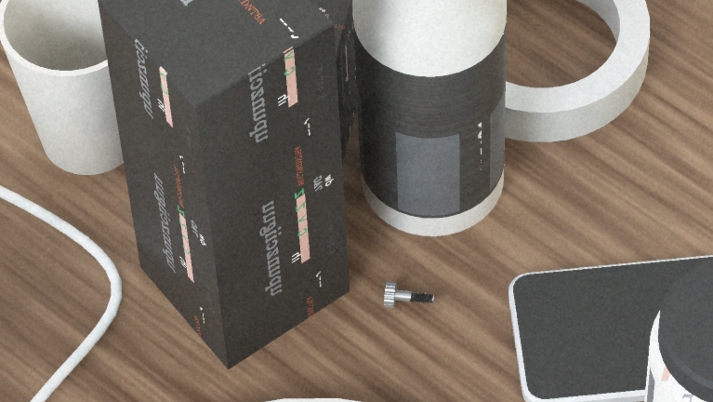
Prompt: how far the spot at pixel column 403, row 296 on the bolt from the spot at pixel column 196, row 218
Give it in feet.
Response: 0.4 feet

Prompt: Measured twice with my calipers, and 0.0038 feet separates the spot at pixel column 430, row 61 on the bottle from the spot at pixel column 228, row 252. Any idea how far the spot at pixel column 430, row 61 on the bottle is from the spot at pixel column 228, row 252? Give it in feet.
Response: 0.0038 feet can't be right. It looks like about 0.4 feet.

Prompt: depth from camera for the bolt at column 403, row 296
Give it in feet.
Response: 4.6 feet

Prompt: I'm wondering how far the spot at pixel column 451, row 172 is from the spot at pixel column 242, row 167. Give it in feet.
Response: 0.5 feet

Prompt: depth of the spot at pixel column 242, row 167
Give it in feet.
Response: 4.2 feet

